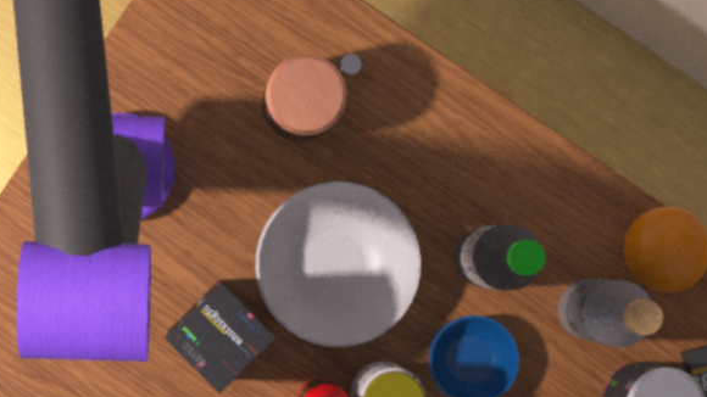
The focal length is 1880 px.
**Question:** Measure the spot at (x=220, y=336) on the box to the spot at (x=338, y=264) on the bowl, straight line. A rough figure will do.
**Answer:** About 0.2m.

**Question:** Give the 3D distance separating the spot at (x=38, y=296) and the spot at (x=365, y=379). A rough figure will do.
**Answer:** 0.6m or so.

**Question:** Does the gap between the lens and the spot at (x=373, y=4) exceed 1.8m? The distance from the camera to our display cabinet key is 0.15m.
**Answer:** yes

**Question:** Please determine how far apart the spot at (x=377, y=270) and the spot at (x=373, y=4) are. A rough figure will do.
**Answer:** I get 0.7m.

